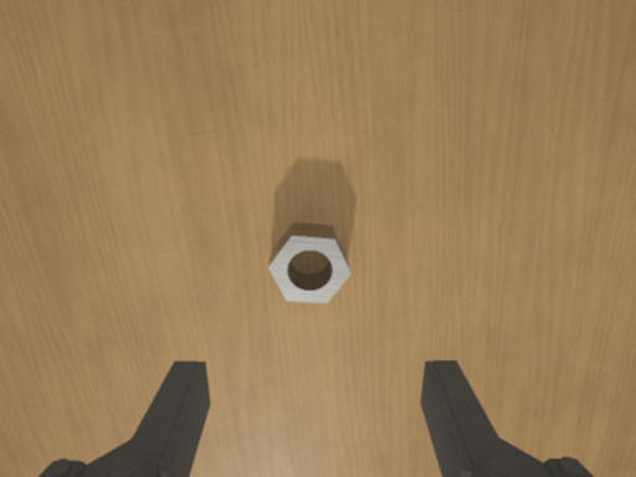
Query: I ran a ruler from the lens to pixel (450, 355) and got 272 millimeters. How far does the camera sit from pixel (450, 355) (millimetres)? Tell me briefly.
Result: Pixel (450, 355) sits 272 millimeters from the camera.
